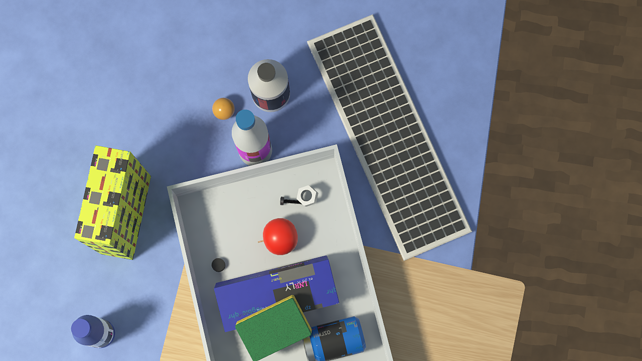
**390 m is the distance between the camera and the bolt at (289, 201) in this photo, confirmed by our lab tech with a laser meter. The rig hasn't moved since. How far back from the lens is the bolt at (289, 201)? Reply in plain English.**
Roughly 1.96 m. The 390 m figure must have the wrong number or unit.

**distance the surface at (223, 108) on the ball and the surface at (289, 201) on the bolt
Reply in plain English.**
My estimate is 0.2 m.

